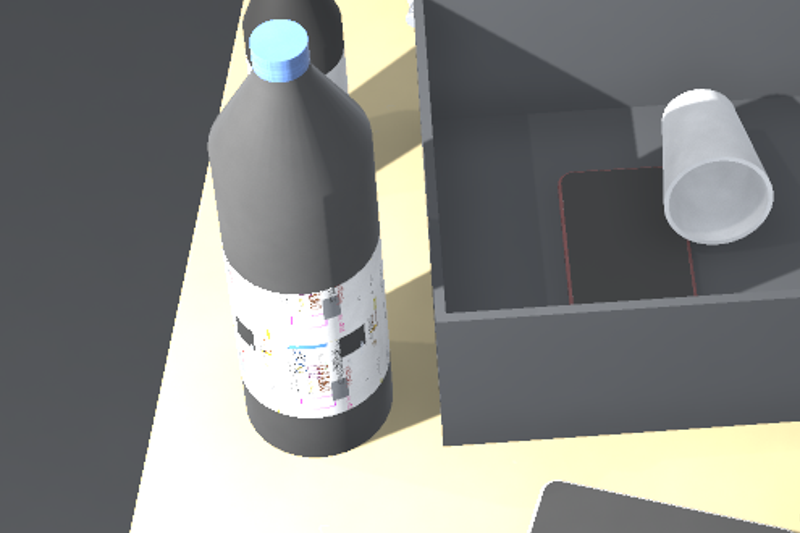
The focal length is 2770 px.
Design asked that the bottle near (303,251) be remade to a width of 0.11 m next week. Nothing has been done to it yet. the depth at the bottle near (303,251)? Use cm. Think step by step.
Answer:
Physical size ≈ 8.5 cm
Opposite edges: (224, 249), (379, 226)
Apparent size = √((379 − 224)² + (249 − 226)²) = 157 px
Distance = focal length × physical size ÷ apparent size = 2770 × 8.5 ÷ 157 = 150.0 cm
